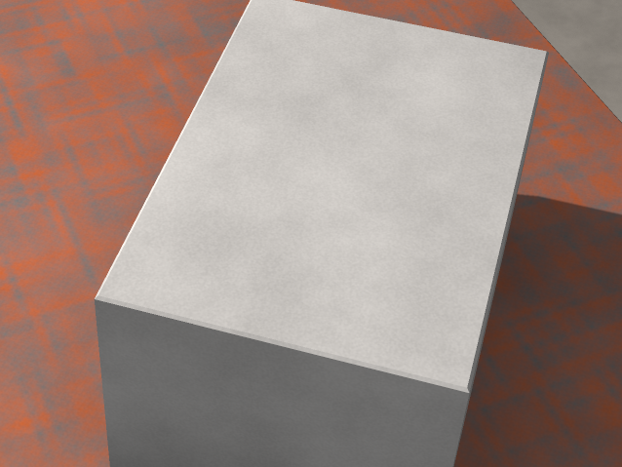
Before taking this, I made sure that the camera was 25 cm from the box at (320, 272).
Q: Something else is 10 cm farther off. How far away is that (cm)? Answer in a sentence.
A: That comes to 35 cm.
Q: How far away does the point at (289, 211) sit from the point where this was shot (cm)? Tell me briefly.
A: 26.1 cm.
